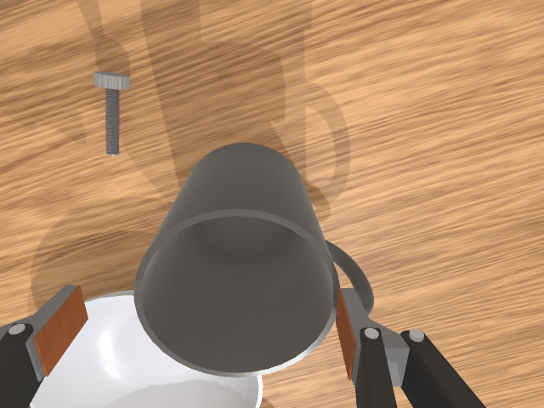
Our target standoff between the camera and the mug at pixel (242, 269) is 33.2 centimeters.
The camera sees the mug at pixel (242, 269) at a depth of 24.7 centimeters.
